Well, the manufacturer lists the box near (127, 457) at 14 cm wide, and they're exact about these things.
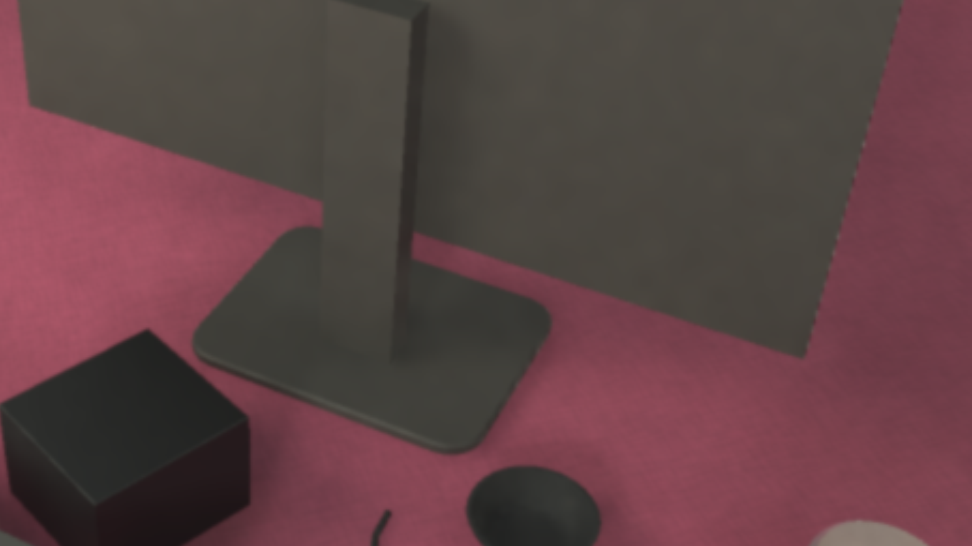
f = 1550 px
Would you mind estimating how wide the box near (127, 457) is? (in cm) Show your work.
Actual size ≈ 14.0 cm (given)
No estimate is needed, so the answer is 14.0 cm.
